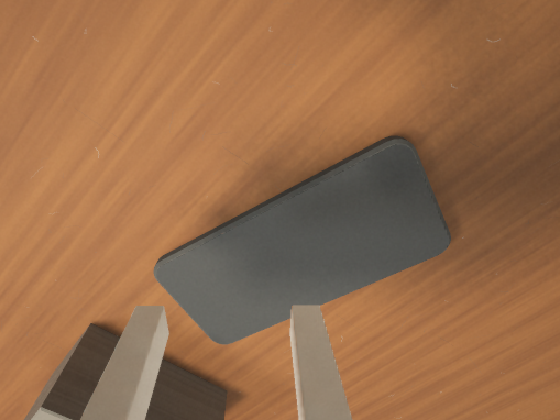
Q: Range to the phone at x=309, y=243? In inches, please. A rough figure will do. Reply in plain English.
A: The distance from the camera to the phone at x=309, y=243 is 7 inches.
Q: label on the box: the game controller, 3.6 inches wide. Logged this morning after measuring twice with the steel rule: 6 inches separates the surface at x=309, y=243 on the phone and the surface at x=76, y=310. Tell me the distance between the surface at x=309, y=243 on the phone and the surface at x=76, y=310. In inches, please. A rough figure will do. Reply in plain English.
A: In the real scene, the surface at x=309, y=243 on the phone and the surface at x=76, y=310 are separated by 6 inches, point to point.
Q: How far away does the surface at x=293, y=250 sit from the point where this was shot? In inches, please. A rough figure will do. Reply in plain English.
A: Along the camera's viewing axis, the surface at x=293, y=250 is 7 inches out.
